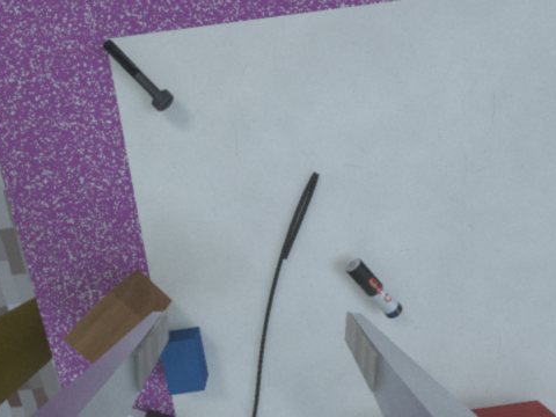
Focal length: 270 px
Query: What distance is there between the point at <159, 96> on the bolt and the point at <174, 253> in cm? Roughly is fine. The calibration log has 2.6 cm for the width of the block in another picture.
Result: 11
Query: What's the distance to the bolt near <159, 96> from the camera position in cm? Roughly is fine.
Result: 18
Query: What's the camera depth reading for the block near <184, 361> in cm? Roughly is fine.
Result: 20
